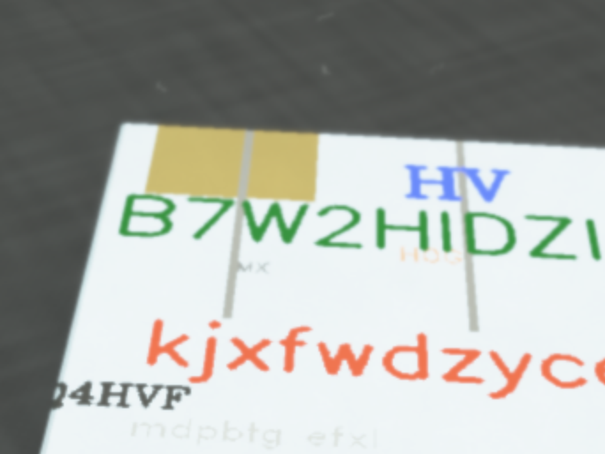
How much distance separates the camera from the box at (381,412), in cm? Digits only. 18.8
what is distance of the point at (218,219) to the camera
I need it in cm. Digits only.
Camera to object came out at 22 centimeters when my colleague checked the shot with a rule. 22
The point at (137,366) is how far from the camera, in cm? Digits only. 19.4
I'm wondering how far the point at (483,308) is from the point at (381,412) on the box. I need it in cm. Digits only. 2.6
